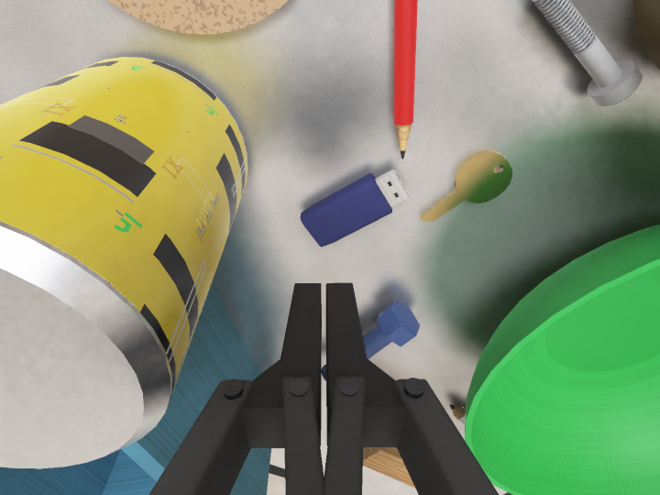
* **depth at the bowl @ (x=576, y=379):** 0.246 metres
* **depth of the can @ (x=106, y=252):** 0.072 metres
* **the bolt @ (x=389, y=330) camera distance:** 0.203 metres
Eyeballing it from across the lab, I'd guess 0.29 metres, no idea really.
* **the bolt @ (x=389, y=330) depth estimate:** 0.203 metres
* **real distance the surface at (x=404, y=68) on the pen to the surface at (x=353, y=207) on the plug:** 0.057 metres
